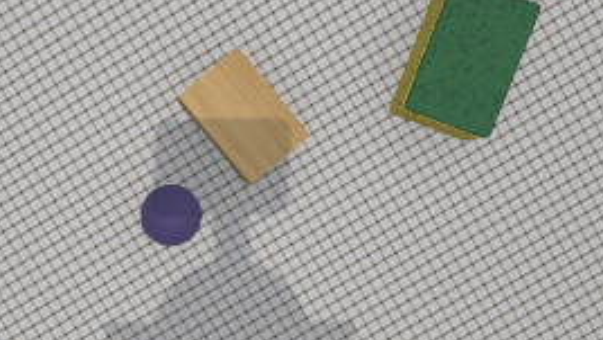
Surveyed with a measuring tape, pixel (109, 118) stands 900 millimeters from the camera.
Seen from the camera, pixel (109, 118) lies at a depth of 900 millimeters.
